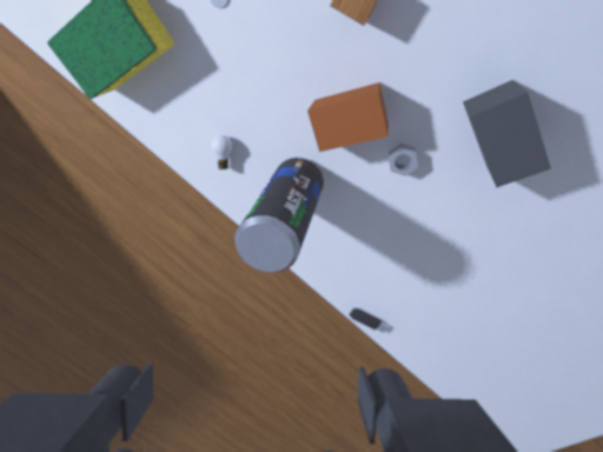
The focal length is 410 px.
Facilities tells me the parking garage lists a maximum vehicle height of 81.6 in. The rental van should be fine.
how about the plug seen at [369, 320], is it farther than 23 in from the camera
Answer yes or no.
No.

